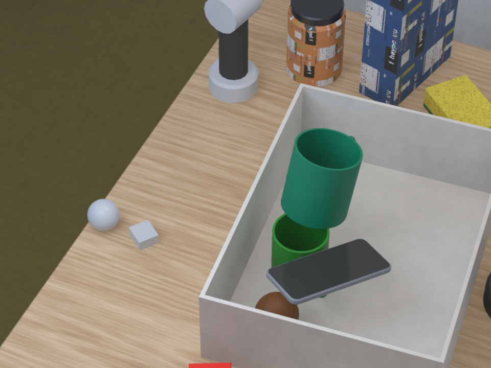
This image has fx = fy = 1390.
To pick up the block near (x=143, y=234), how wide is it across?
roughly 0.03 meters

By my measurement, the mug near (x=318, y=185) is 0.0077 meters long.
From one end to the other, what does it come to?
About 0.13 meters, going by the photo. Is 0.0077 meters a typo?

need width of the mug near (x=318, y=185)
roughly 0.09 meters

